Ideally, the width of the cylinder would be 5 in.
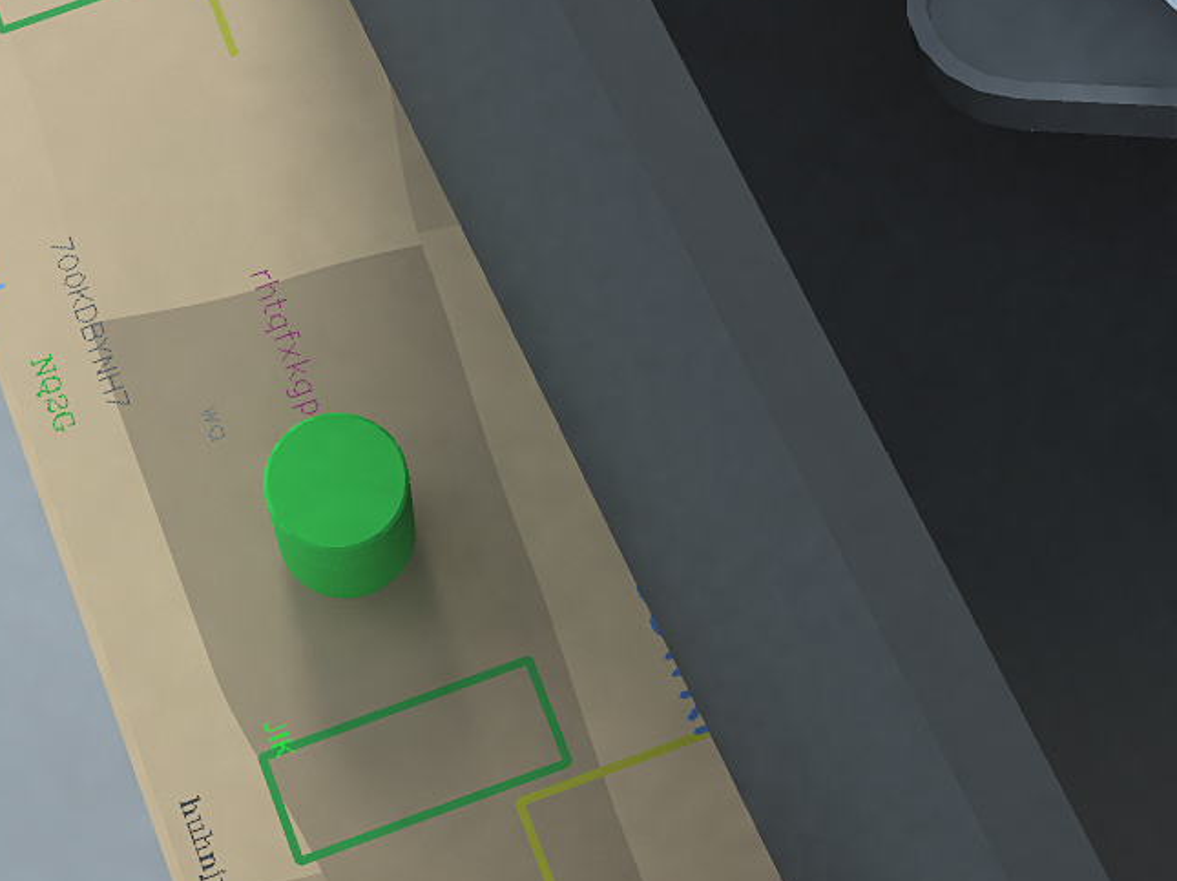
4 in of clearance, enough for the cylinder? yes
